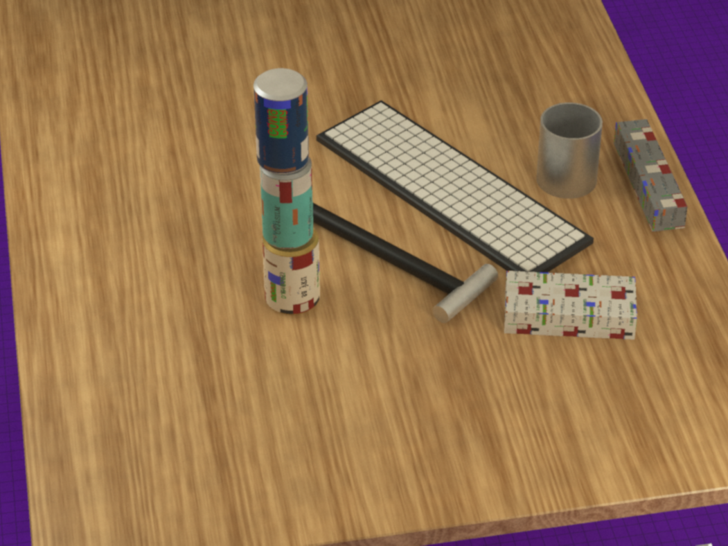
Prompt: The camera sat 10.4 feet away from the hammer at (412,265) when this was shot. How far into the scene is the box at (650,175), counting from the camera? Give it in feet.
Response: 10.8 feet

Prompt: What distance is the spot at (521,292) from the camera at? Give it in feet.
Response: 10.1 feet

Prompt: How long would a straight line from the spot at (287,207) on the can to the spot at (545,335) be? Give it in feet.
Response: 1.5 feet

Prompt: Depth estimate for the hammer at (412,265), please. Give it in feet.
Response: 10.4 feet

